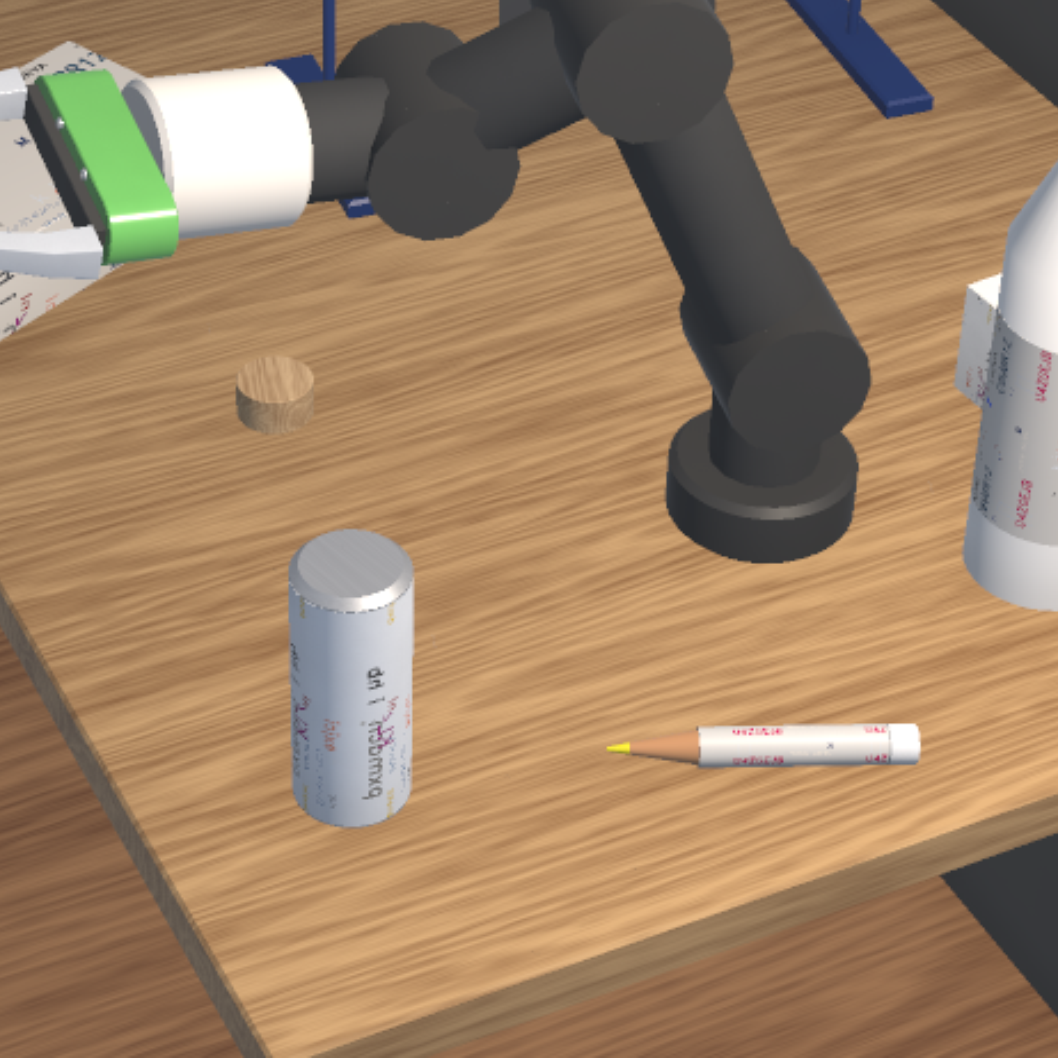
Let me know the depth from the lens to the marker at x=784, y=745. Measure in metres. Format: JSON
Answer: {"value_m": 1.47}
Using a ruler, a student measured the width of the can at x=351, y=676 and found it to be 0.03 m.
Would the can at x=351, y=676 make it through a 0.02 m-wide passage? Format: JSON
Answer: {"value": false}
